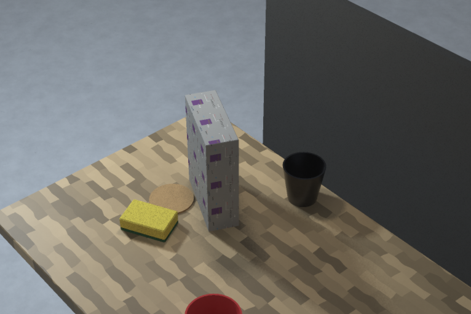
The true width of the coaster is 0.08 m.
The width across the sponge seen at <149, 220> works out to 0.06 m.
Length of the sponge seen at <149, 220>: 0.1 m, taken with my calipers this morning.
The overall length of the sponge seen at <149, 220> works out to 0.1 m.
